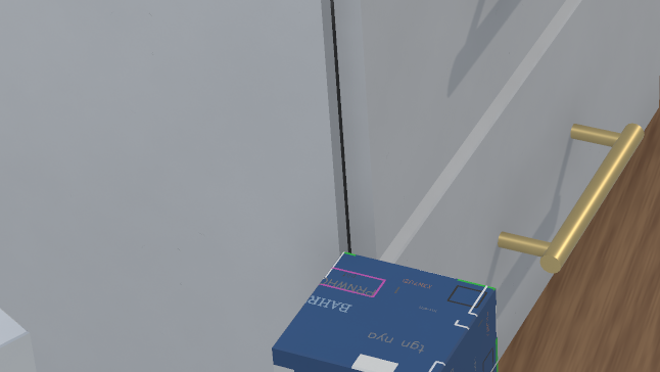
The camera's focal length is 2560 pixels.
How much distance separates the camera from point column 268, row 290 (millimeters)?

Around 1128 millimeters.

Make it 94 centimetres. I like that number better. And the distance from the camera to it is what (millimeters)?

Around 1128 millimeters.

